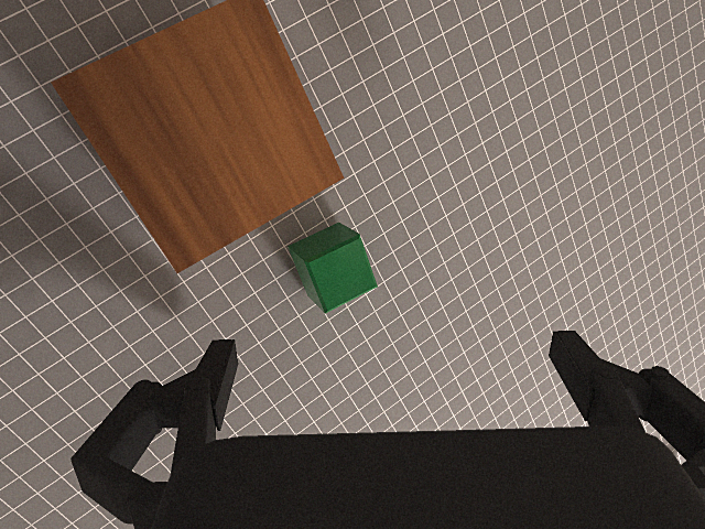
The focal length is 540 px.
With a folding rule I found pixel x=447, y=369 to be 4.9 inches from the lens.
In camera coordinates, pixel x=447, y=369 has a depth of 4.9 inches.
